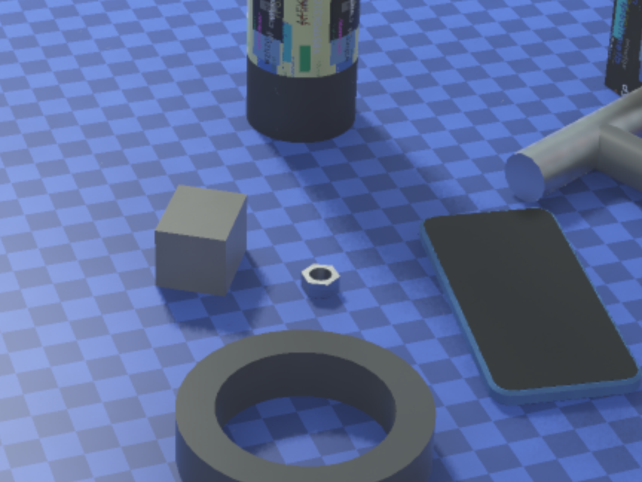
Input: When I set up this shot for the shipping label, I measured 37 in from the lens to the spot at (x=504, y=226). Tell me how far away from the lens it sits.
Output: It's 37 in away.
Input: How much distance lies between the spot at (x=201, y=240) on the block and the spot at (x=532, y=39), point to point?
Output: Straight line: 12.4 in.
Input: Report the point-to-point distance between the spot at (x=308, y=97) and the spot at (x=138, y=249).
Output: I get 5.2 in.
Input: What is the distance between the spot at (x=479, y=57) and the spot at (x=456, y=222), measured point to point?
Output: It comes to 7.3 in.
